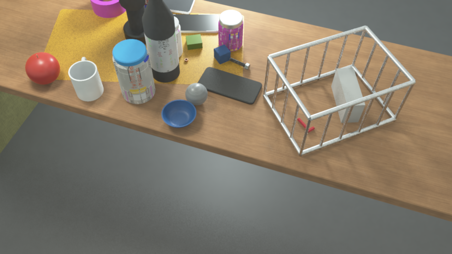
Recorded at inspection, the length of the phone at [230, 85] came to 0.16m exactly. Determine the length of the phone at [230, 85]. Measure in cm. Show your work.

Physical size = 16.0 cm (as stated)
There's nothing to calculate: the length is 16.0 cm.
